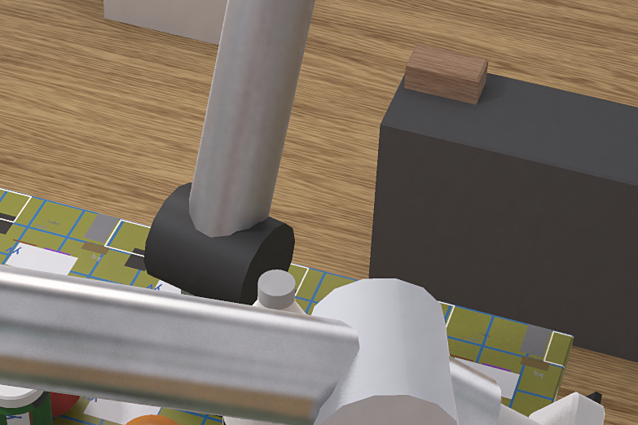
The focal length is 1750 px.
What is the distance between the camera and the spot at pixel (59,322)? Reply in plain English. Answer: The spot at pixel (59,322) is at a depth of 103 cm.
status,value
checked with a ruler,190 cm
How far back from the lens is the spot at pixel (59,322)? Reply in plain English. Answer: Measured from the camera, the spot at pixel (59,322) is 190 cm away.
